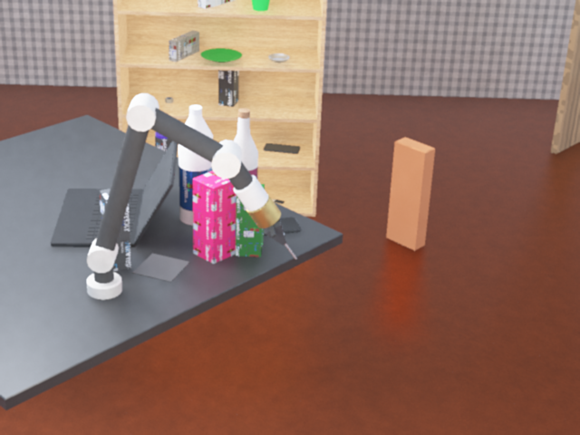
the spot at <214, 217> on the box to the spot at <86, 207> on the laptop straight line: 1.5 ft
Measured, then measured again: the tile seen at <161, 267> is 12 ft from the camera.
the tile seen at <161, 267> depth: 12 ft
